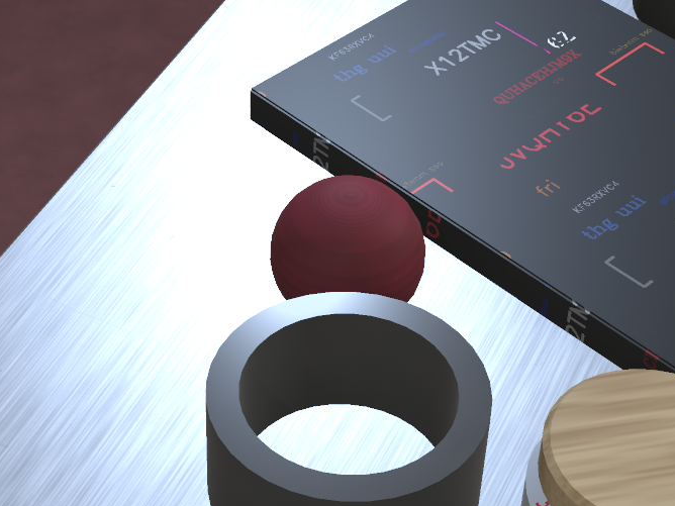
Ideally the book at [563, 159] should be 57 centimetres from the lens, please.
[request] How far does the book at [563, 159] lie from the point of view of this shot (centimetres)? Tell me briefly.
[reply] The camera depth at the book at [563, 159] is 76.6 centimetres.
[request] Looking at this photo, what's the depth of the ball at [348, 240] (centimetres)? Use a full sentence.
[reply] In camera coordinates, the ball at [348, 240] has a depth of 66.9 centimetres.
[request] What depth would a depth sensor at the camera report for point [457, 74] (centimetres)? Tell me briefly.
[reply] The distance between the lens and point [457, 74] is 80.8 centimetres.
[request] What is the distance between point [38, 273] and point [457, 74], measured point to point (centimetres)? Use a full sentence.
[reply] The direct distance between point [38, 273] and point [457, 74] works out to 21.1 centimetres.
